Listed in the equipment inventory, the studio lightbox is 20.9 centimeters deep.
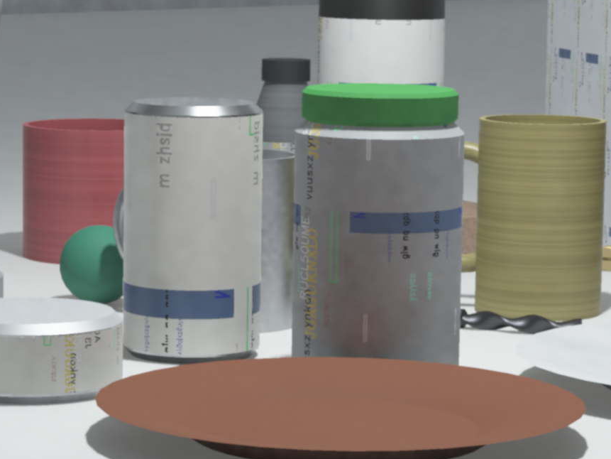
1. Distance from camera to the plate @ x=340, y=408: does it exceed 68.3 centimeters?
Yes.
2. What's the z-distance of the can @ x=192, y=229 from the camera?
120.2 centimeters.
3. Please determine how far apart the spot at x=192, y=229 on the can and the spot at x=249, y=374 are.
10.4 centimeters.
